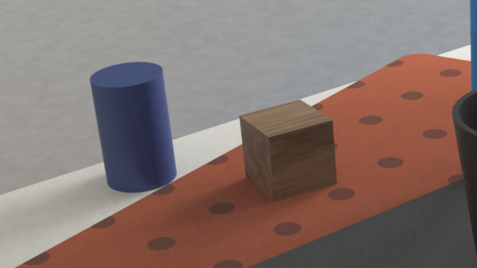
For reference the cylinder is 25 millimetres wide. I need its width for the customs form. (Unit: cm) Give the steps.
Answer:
True span ≈ 2.5 cm, as given
Answer: 2.5 cm
